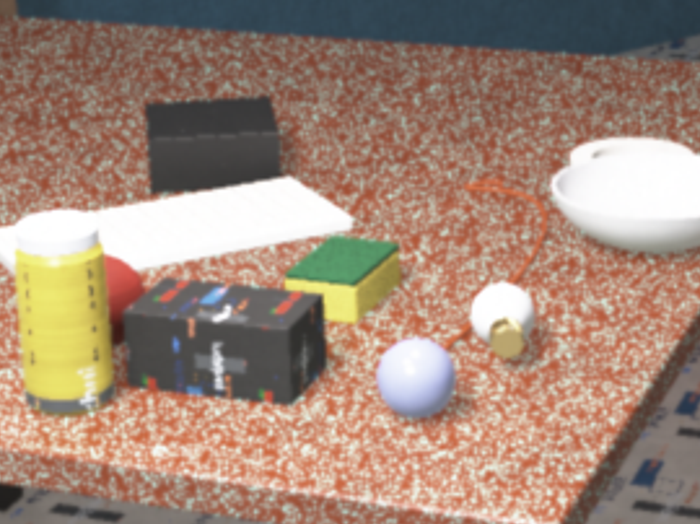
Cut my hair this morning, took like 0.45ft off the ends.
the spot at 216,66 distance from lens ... 8.6ft
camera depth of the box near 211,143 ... 7.1ft
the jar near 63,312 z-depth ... 5.5ft
